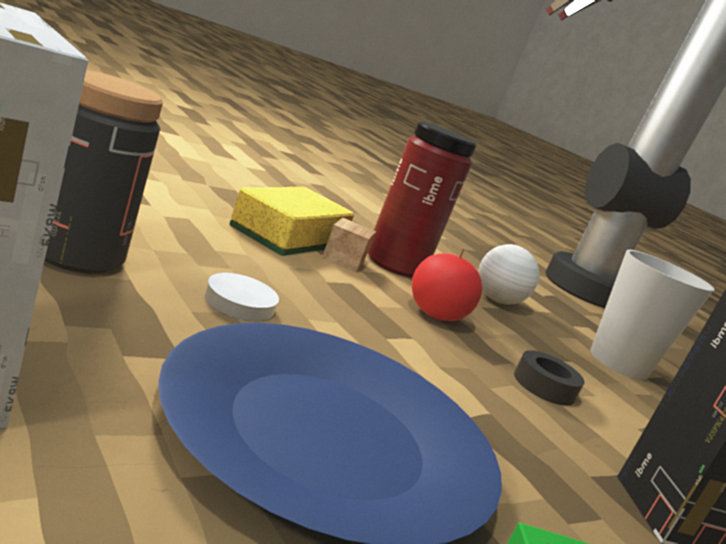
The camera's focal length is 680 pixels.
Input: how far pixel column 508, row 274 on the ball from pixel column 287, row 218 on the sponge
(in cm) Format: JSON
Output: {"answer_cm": 24.2}
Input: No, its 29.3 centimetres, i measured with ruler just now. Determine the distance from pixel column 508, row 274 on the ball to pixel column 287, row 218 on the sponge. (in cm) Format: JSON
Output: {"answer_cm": 29.3}
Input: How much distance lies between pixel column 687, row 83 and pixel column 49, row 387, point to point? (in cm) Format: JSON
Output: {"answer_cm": 94}
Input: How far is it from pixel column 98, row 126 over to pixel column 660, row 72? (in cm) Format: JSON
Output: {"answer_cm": 487.4}
